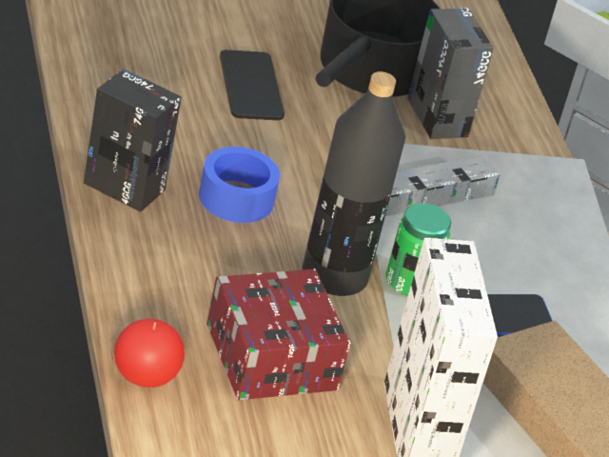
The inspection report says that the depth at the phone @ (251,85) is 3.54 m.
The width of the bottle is 0.1 m.
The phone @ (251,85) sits 3.54 m from the camera.
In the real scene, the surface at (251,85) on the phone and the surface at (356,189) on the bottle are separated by 0.56 m, point to point.
